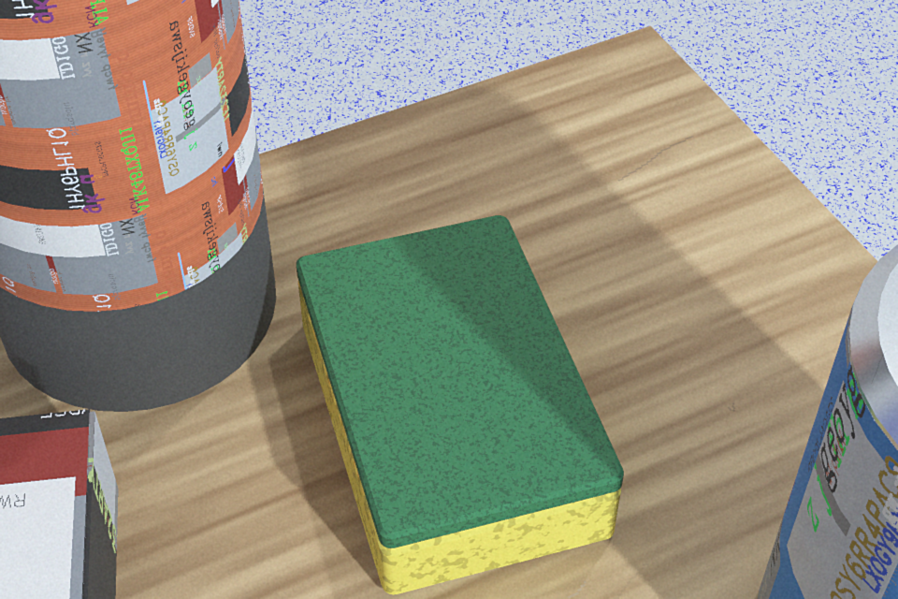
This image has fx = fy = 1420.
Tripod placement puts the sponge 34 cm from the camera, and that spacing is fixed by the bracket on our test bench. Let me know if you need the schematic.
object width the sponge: 6 cm
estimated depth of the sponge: 34 cm
